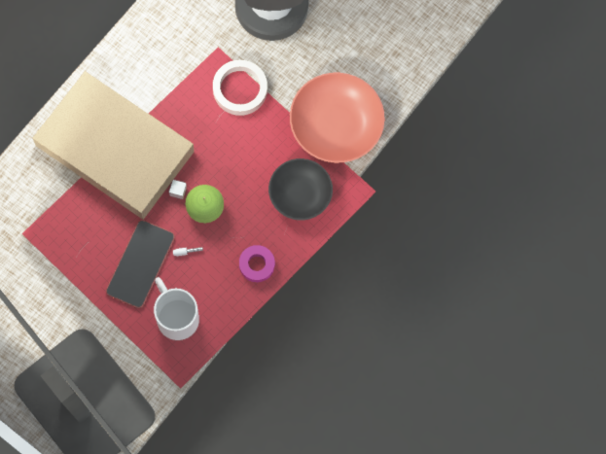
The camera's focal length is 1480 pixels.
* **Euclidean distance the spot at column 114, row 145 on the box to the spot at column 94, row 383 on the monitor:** 43 centimeters
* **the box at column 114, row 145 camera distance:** 270 centimeters
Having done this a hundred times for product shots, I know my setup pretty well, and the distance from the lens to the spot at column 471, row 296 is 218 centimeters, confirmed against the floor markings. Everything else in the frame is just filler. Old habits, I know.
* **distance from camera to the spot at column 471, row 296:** 218 centimeters
